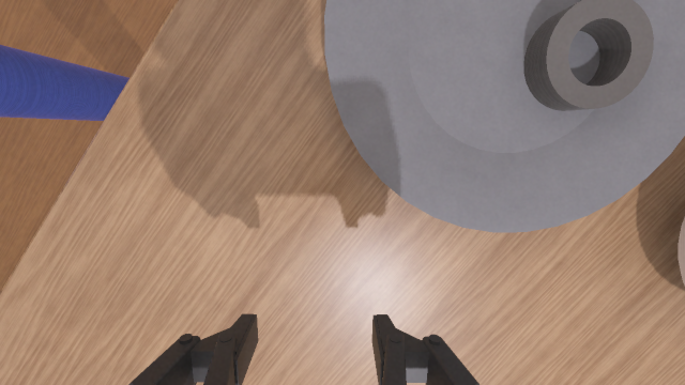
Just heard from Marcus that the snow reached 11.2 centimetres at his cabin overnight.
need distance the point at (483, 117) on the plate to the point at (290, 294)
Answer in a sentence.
The vector from the point at (483, 117) on the plate to the point at (290, 294) has a length of 16.1 centimetres.

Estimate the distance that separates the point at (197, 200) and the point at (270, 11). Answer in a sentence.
The Euclidean distance from the point at (197, 200) to the point at (270, 11) measures 11.6 centimetres.

